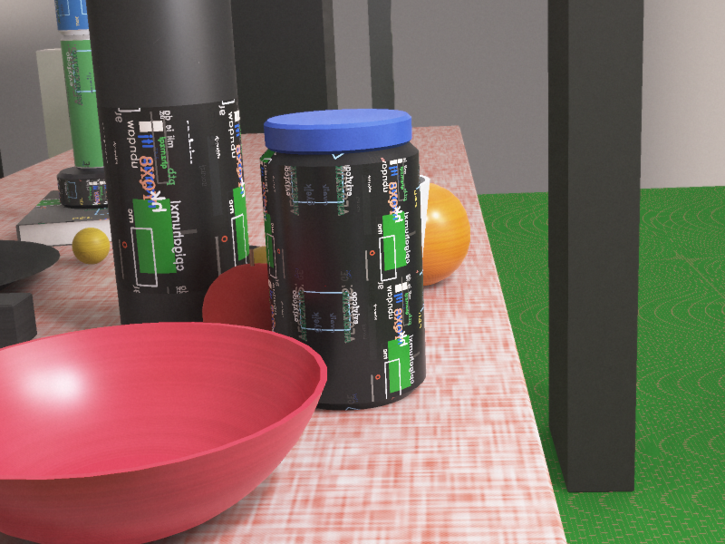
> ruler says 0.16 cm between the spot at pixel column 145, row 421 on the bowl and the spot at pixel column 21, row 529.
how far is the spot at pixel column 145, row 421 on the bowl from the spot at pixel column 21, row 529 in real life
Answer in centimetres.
That 0.16 cm doesn't fit this picture. I'd estimate 13.3 cm.
